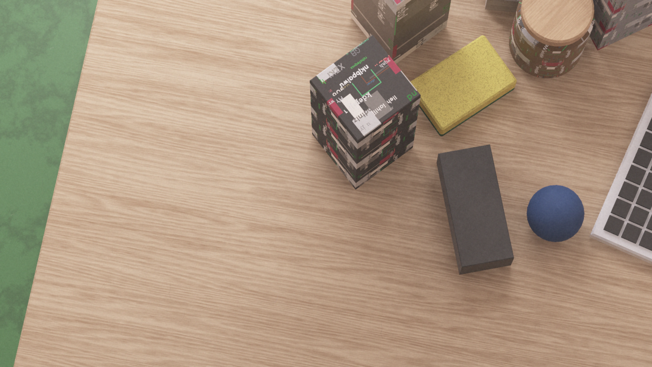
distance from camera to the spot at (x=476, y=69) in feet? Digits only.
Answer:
6.5
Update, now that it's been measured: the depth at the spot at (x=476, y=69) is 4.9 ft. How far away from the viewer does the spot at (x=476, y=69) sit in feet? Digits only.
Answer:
4.9
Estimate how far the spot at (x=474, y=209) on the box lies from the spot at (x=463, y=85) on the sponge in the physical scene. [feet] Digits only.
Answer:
0.3
